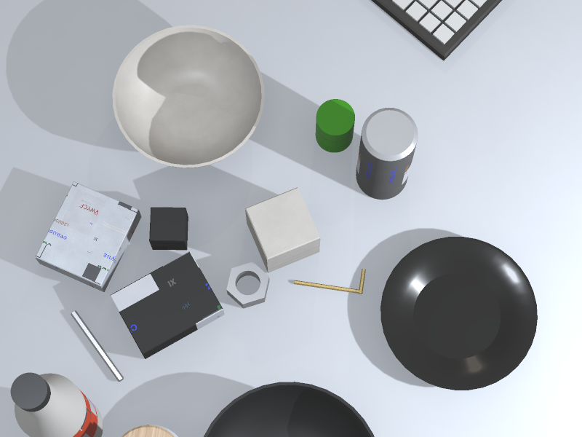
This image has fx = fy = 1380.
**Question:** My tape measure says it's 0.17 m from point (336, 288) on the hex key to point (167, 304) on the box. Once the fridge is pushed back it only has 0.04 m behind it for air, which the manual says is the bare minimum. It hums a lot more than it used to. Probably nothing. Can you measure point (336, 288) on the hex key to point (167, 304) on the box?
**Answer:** 0.17 m

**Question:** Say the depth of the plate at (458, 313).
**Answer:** About 1.38 m

